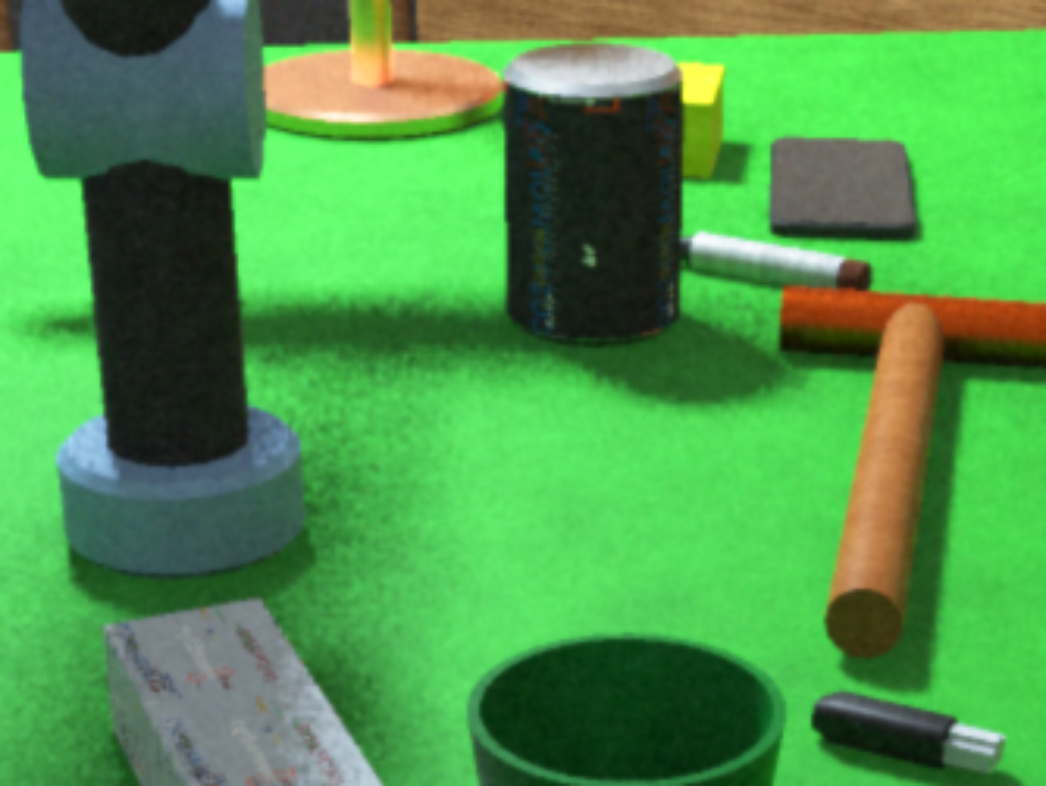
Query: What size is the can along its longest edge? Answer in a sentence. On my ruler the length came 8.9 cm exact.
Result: No need to estimate: it's 8.9 cm.
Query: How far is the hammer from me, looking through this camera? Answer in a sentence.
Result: The camera is 64.6 cm from the hammer.
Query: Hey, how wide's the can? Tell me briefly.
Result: 5.2 cm
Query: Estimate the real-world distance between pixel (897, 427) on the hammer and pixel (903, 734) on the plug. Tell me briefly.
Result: 14.5 cm
